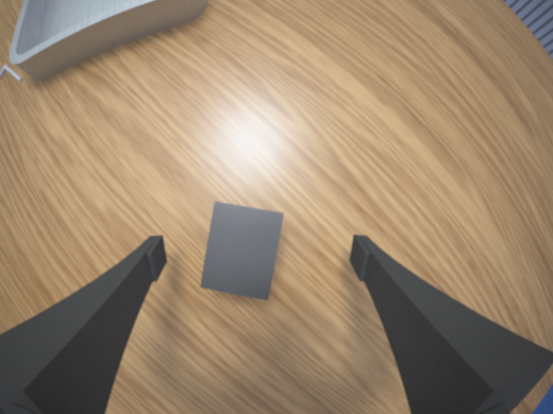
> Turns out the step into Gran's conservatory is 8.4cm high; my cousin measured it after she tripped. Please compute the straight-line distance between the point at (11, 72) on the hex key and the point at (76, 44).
8.6cm
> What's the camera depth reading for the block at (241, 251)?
11cm
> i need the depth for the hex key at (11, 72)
13.5cm
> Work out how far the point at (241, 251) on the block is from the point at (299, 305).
4.9cm
